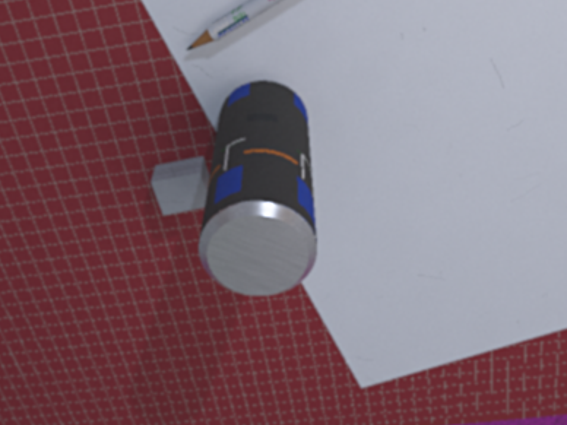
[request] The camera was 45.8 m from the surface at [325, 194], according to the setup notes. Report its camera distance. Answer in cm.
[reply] That 45.8 m doesn't fit this picture. I'd estimate 45.8 centimeters.
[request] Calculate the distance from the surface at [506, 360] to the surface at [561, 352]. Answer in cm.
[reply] 4 centimeters
